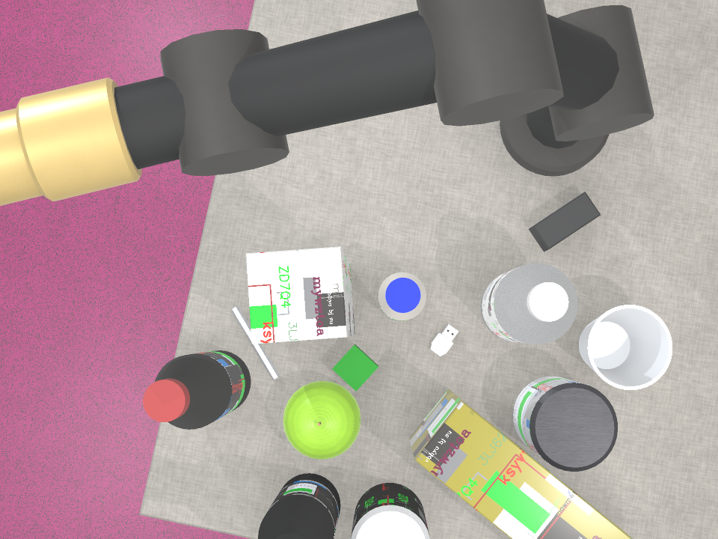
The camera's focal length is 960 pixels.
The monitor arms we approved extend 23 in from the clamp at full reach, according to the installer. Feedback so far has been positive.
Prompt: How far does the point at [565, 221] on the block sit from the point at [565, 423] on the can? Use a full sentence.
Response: The segment joining the point at [565, 423] on the can and the point at [565, 221] on the block has a length of 7.7 in.

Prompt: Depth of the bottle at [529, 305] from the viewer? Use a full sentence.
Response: Relative to the camera, the bottle at [529, 305] sits at a depth of 28.6 in.

